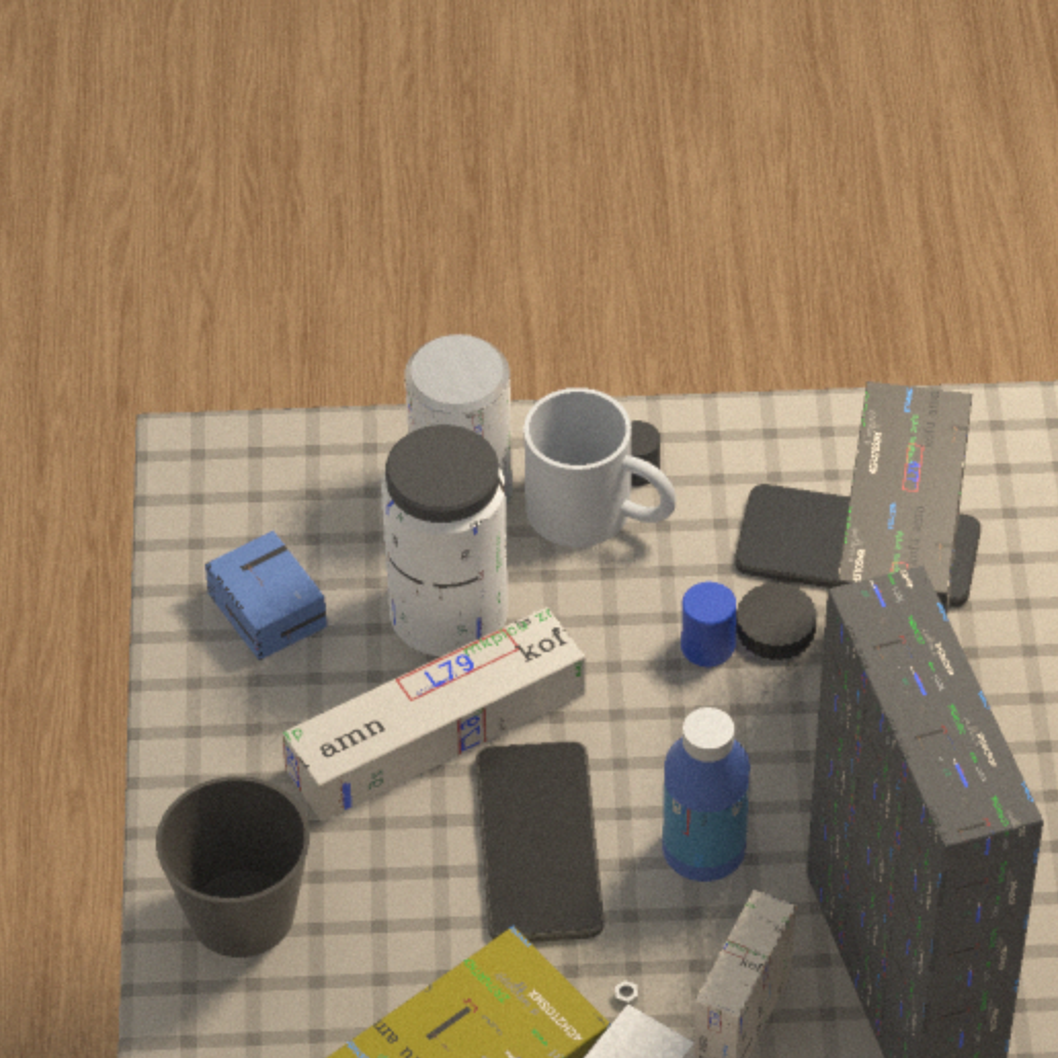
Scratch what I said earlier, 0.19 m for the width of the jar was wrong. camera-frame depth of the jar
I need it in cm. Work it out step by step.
True size ≈ 7.3 cm
Edge pixels: (386, 543), (505, 536)
Apparent size = √((505 − 386)² + (543 − 536)²) = 119 px
Focal length ≈ 4000 px
Distance from the camera = focal length × true size / apparent size = 4000 × 7.3 / 119 = 245.4 cm
